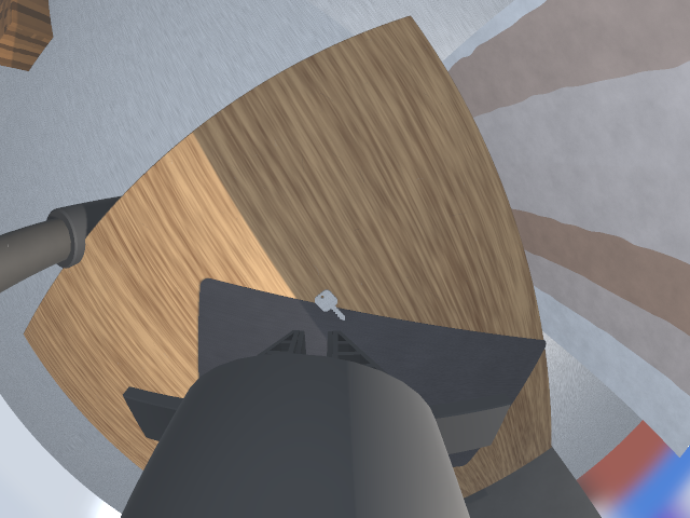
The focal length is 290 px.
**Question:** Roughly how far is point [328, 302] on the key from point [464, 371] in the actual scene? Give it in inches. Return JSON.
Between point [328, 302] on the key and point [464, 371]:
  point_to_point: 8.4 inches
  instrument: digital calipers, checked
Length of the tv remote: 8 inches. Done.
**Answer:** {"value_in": 8.4}

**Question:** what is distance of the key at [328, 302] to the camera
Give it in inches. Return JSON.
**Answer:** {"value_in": 11.7}

